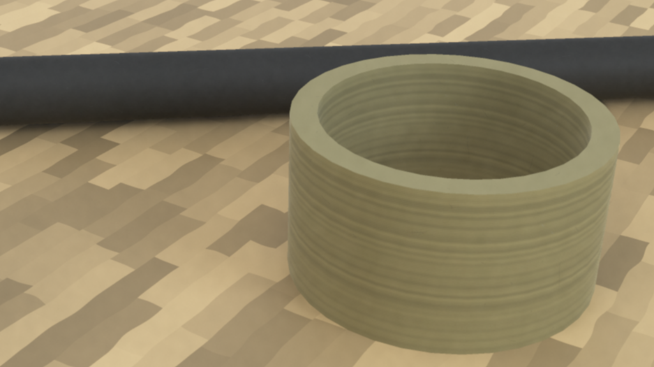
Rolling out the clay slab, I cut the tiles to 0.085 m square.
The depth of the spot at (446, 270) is 0.272 m.
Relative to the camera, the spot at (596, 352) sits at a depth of 0.286 m.
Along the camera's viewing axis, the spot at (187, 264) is 0.318 m out.
